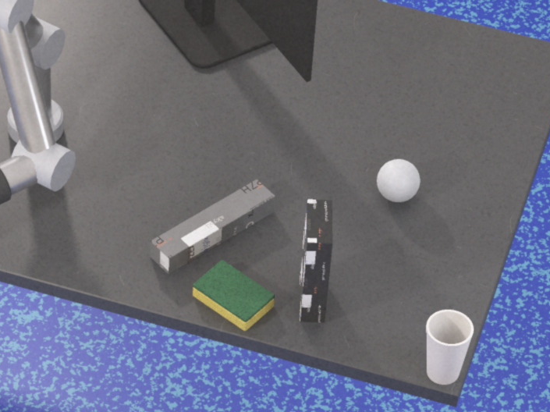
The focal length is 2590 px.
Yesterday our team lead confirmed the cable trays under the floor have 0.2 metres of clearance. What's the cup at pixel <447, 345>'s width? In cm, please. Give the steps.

Distance ≈ 372.6 cm
Edges: (427, 347), (467, 347)
Size in the image = 467 - 427 = 40 px
True size = distance * size in the image / focal length = 372.6 * 40 / 2590 = 5.8 cm
